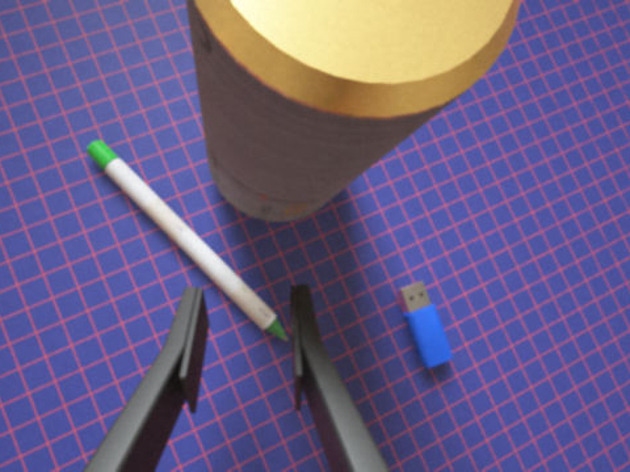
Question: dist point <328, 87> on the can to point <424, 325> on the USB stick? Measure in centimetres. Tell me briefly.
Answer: 14.5 centimetres or so.

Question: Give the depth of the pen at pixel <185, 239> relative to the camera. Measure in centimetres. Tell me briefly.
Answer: About 16.2 centimetres from the camera.

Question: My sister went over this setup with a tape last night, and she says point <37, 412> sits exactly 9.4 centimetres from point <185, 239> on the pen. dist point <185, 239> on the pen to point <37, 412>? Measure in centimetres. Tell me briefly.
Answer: No need to estimate: it's 9.4 centimetres.

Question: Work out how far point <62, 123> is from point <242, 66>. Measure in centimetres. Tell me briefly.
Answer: It comes to 14.4 centimetres.

